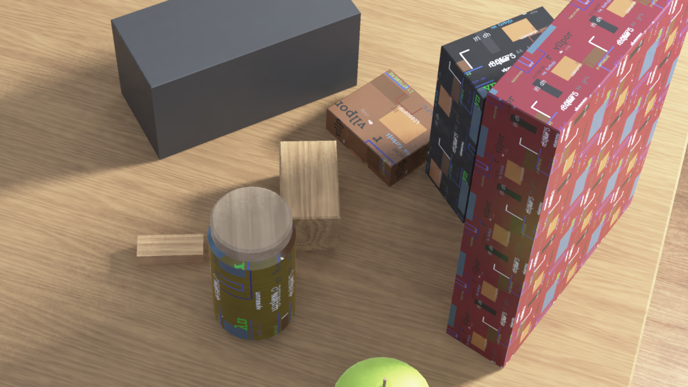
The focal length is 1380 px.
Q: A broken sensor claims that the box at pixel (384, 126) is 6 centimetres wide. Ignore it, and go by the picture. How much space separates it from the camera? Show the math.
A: Actual span ≈ 8.9 cm
Opposite edges: (352, 92), (426, 160)
Span in the image = √((426 - 352)² + (160 - 92)²) = 100 px
Distance from the camera = focal length · actual span / span in the image = 1380 · 8.9 / 100 = 122.8 cm
